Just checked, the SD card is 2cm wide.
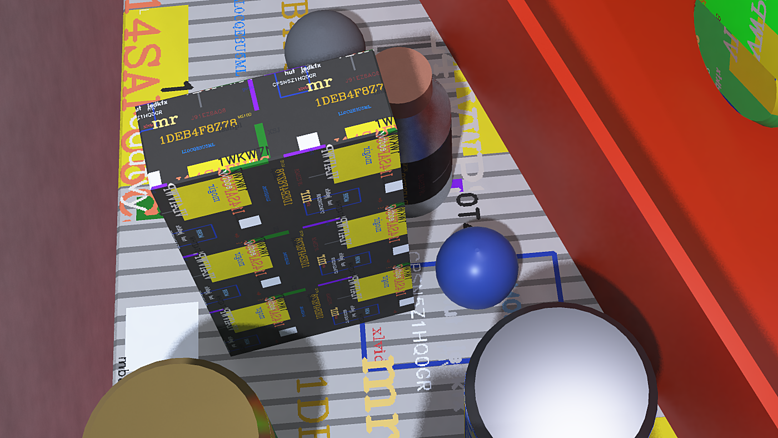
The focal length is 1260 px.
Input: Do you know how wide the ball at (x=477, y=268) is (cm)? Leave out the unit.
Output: 4
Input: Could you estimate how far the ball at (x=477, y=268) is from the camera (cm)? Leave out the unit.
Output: 58
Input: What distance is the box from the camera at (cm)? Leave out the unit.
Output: 49
